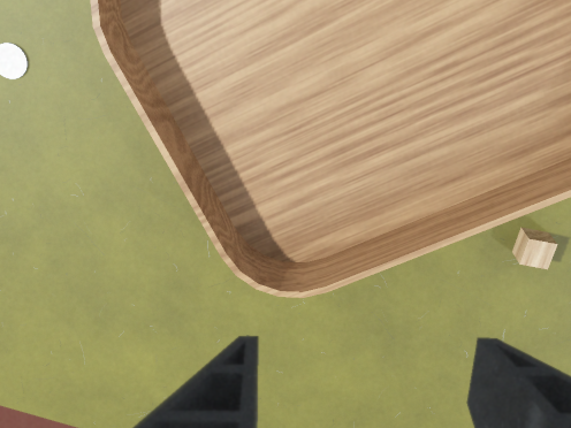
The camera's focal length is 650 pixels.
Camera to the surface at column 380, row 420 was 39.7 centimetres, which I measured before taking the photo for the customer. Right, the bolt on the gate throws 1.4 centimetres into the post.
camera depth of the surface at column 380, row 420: 39.7 centimetres
